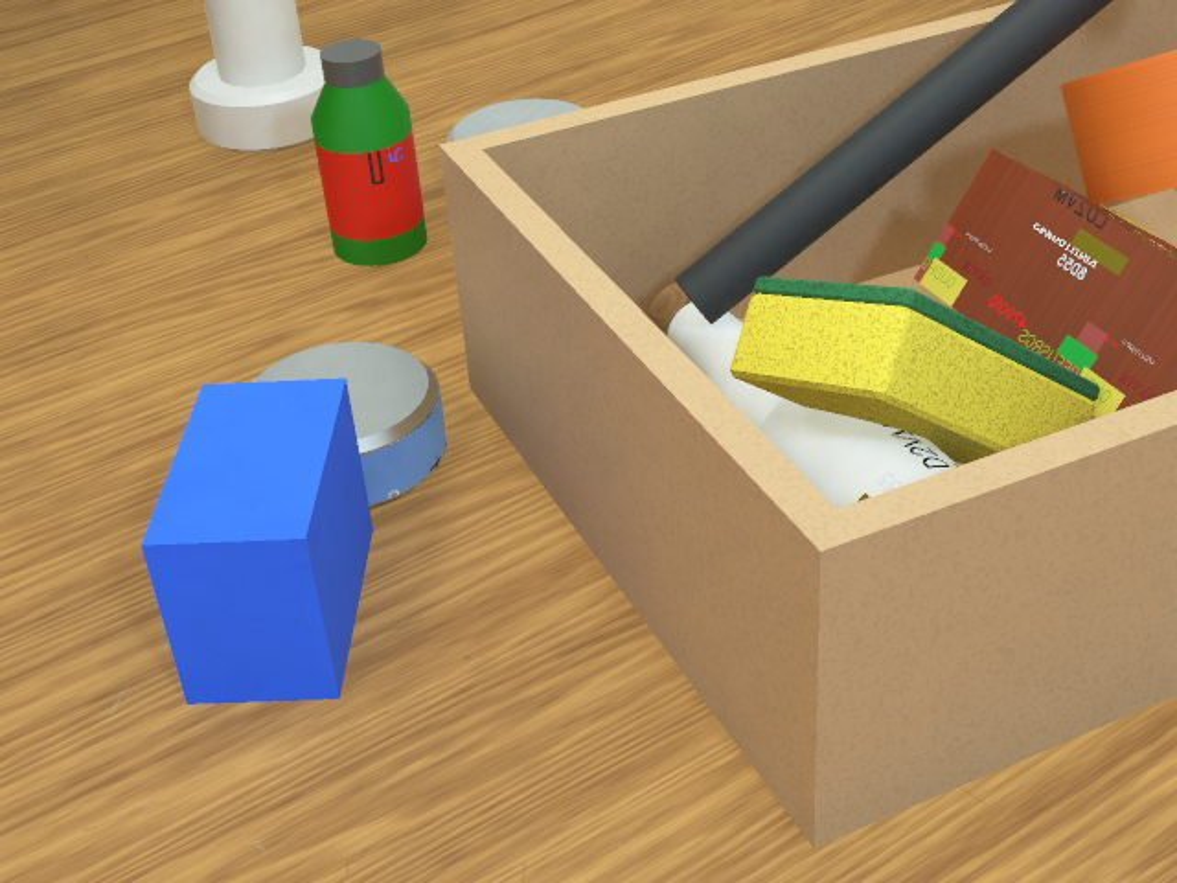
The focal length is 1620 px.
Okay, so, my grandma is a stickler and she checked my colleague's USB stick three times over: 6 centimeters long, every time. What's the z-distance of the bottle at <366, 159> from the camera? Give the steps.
Actual span ~ 11.1 cm
Edge pixels: (348, 41), (384, 263)
Apparent span = sqrt((384 - 348)**2 + (263 - 41)**2) = 225 px
Distance = focal length * actual span / apparent span = 1620 * 11.1 / 225 = 79.9 cm
